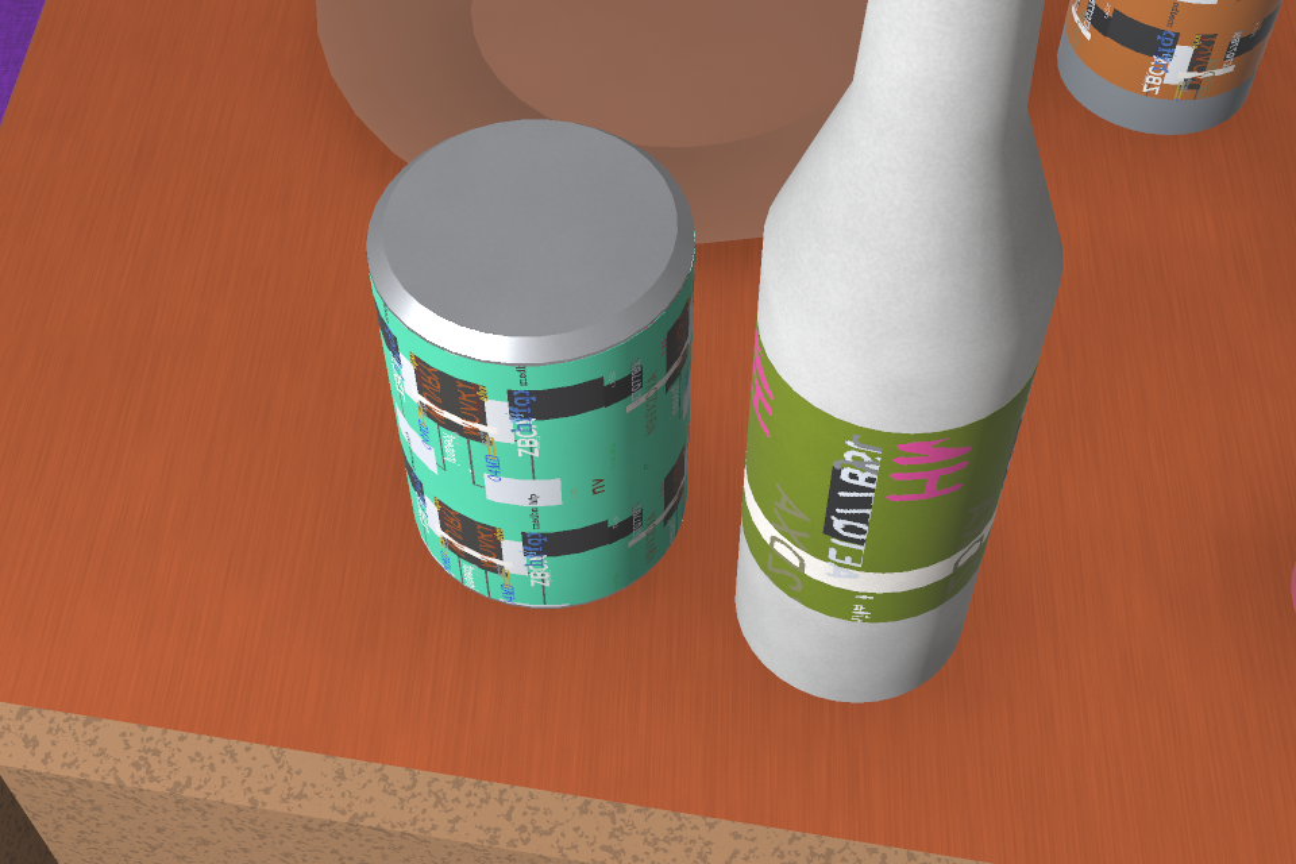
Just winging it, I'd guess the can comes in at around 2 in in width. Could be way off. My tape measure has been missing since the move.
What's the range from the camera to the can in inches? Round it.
15 in.

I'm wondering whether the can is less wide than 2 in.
No.

